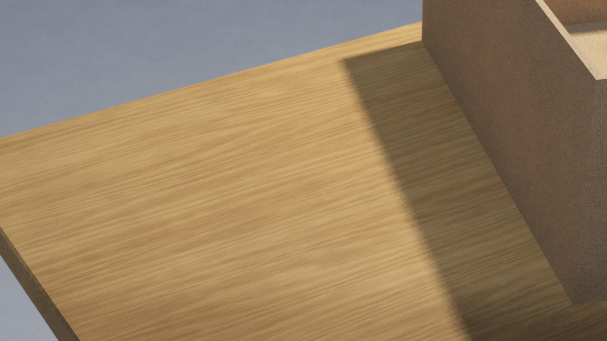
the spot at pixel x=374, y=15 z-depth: 281.4 cm
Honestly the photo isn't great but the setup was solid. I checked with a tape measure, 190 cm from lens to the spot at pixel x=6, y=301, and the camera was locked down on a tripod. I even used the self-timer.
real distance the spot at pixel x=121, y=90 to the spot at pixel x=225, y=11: 34.1 cm
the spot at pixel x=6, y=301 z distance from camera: 190 cm
